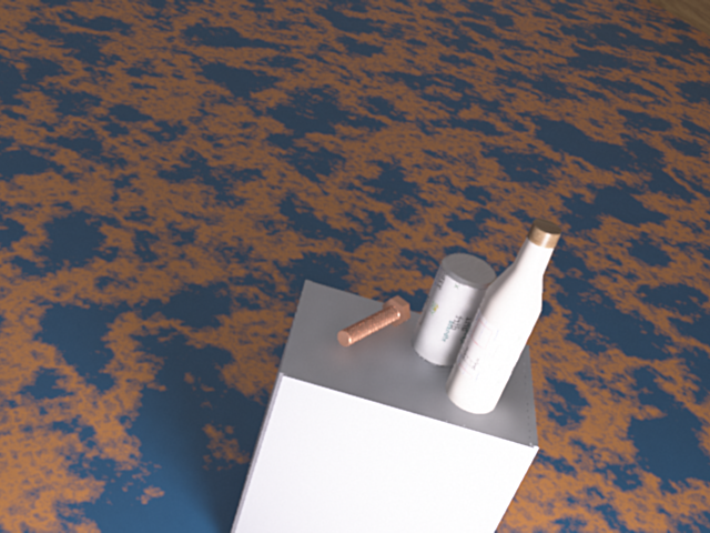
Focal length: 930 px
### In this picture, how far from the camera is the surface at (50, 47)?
2210 mm

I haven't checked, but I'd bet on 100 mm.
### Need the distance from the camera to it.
2210 mm

